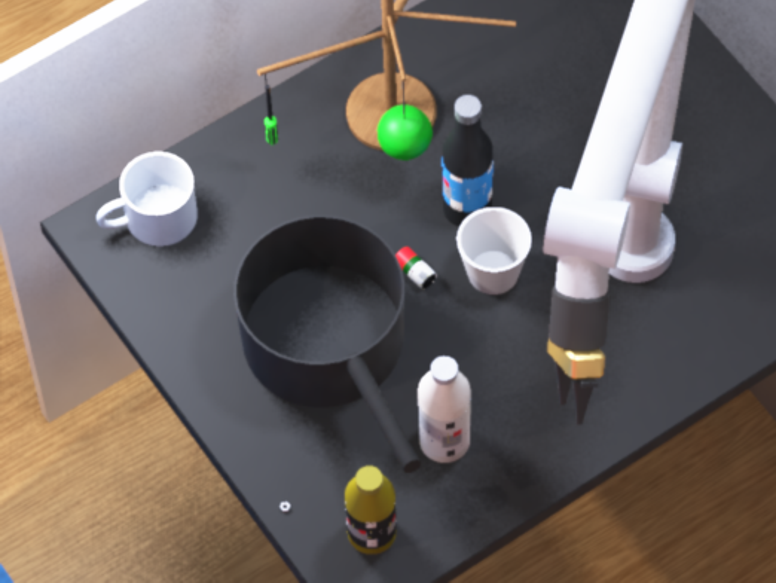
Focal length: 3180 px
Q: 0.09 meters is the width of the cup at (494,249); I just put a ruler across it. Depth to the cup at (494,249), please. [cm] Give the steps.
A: Real size = 9.0 cm (as stated)
Edge pixels: (460, 251), (526, 251)
Apparent size = 526 - 460 = 66 px
Depth = focal length · real size / apparent size = 3180 · 9.0 / 66 = 433.6 cm
